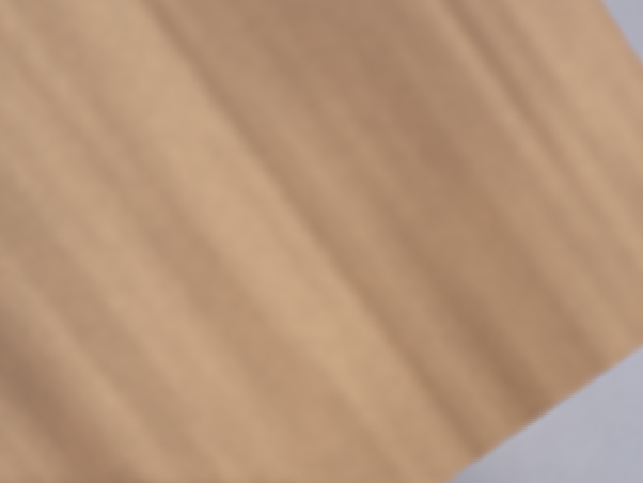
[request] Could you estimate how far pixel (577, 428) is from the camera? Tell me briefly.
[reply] 14.3 centimetres or so.
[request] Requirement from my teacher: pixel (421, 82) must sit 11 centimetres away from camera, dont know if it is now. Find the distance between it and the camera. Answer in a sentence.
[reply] It's roughly 7.8 centimetres from the lens.
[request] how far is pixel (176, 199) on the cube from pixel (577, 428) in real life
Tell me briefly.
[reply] 8.2 centimetres or so.
